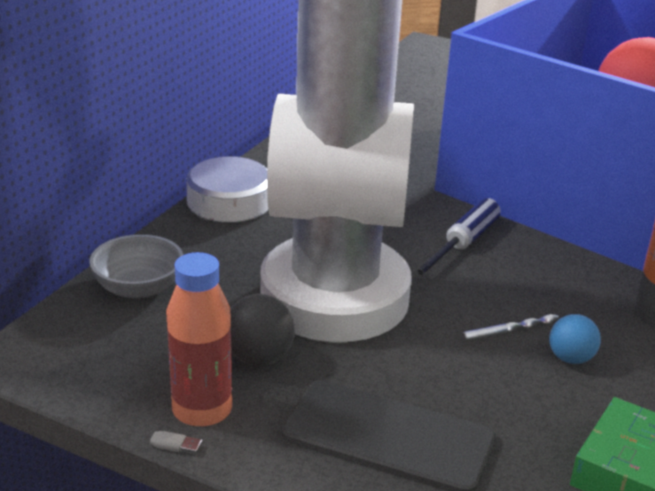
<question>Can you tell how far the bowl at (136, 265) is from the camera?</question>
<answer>approximately 921 millimeters</answer>
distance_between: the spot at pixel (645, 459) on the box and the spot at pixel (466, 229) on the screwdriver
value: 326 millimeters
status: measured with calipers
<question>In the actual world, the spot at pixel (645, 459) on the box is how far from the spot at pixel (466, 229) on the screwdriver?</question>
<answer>326 millimeters</answer>
